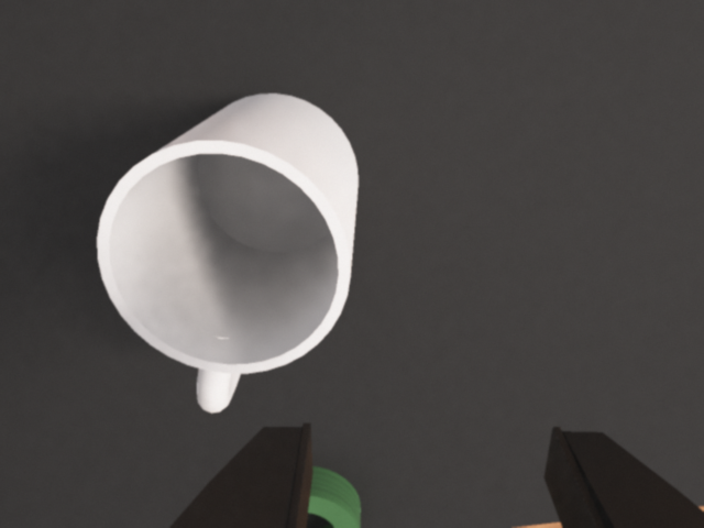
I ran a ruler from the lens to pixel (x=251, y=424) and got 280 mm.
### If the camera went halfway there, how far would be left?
140 mm.

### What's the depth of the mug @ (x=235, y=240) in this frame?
~237 mm.

